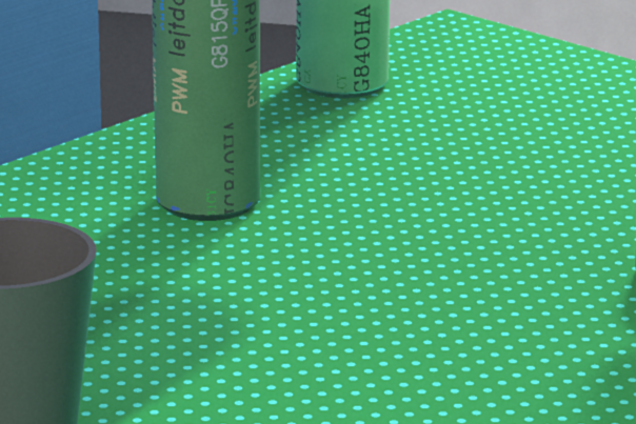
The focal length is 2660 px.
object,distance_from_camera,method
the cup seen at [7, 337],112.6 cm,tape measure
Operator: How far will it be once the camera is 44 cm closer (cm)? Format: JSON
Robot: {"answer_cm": 68.6}
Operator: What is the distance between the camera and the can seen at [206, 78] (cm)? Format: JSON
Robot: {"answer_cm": 139.3}
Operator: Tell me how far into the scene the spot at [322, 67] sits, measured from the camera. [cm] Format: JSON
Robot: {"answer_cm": 160.1}
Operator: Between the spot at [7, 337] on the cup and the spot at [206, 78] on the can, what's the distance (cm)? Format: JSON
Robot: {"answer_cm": 30.3}
